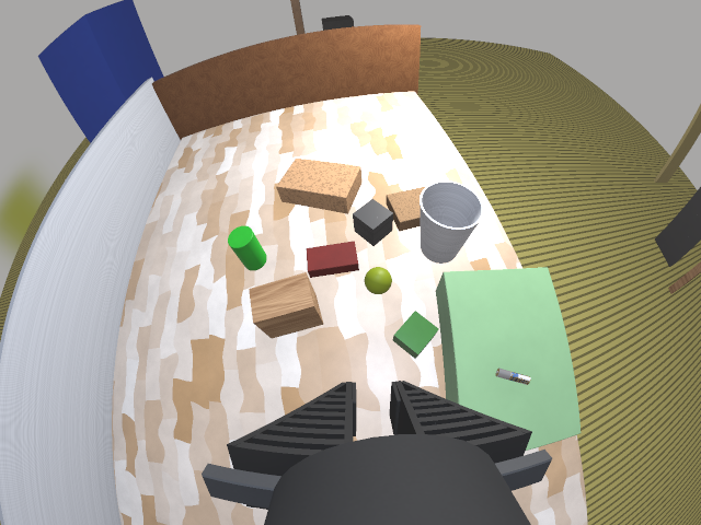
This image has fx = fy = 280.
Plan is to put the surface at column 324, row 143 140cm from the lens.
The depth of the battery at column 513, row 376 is 27.1cm.
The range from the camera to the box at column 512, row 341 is 30.2cm.
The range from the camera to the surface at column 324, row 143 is 62.4cm.
